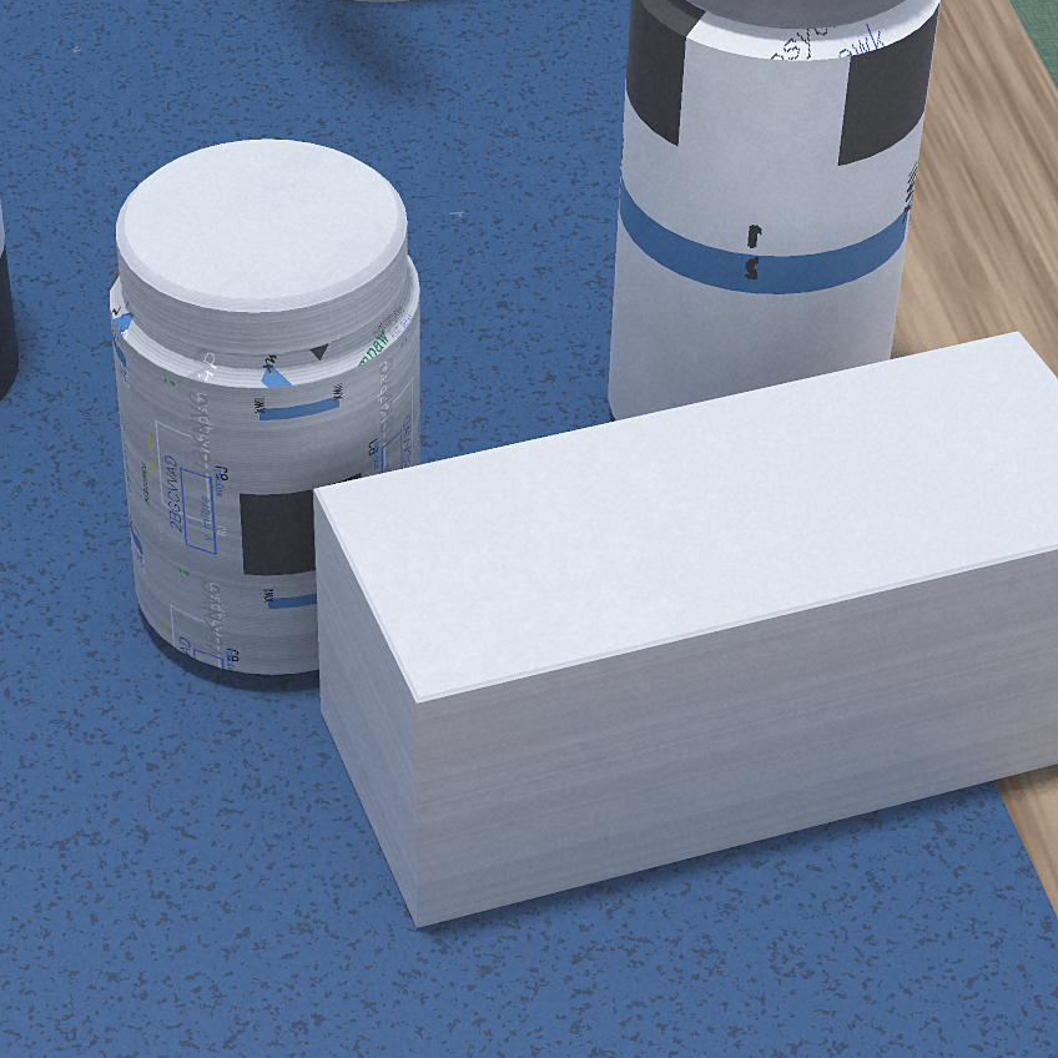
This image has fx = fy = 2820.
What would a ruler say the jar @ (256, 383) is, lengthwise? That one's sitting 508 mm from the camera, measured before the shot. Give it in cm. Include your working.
Distance = 50.8 cm (as stated)
Edges: (265, 140), (265, 673)
Size in pixels = 673 - 140 = 533 px
True size = distance * size in pixels / focal length = 50.8 * 533 / 2820 = 9.6 cm
